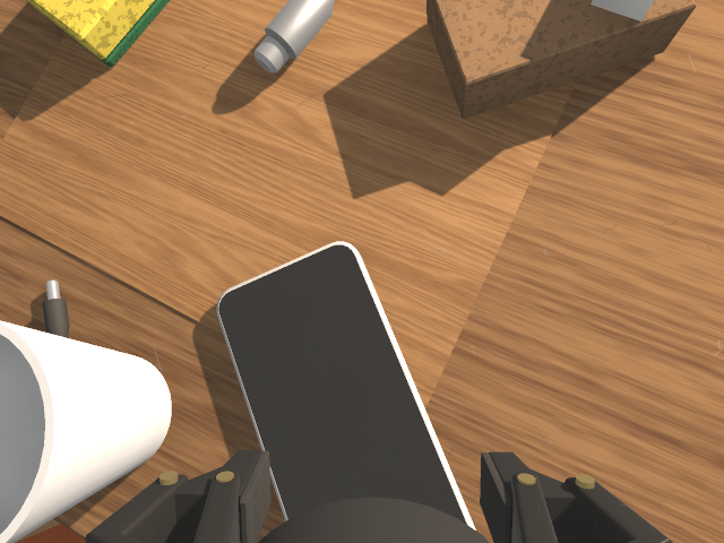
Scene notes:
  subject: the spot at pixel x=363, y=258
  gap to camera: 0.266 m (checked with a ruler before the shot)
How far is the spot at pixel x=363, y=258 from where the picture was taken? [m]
0.266 m.
